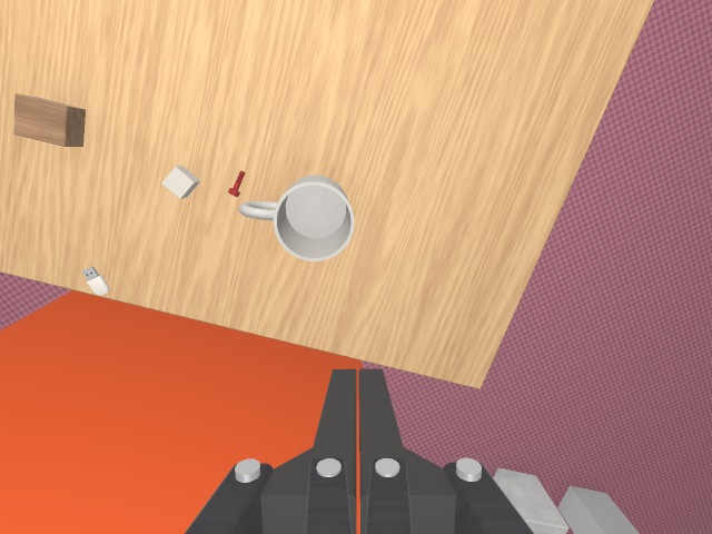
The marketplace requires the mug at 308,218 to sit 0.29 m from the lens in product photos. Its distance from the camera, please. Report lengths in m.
Close to 0.434 m.
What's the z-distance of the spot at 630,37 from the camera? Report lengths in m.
The spot at 630,37 sits about 0.41 m away.
